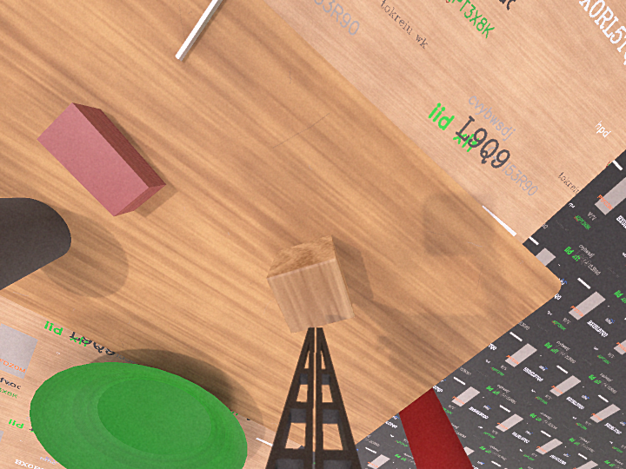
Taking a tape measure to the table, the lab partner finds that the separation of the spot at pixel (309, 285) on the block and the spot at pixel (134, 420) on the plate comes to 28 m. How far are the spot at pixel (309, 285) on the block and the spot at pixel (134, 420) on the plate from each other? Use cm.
About 28.5 cm, going by the photo. Is 28 m a typo?
